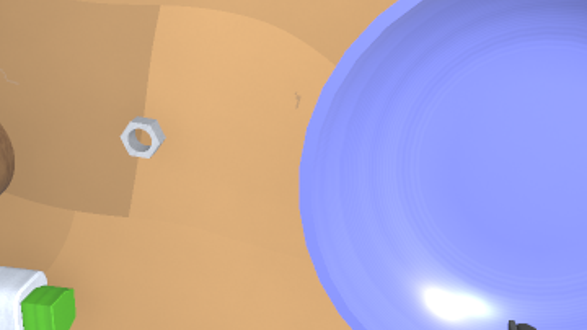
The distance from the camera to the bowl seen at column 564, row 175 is 198 millimetres.
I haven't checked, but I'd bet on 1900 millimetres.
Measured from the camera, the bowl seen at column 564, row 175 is 198 millimetres away.
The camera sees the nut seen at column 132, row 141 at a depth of 221 millimetres.
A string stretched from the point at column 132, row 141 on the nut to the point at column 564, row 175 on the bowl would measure 115 millimetres.
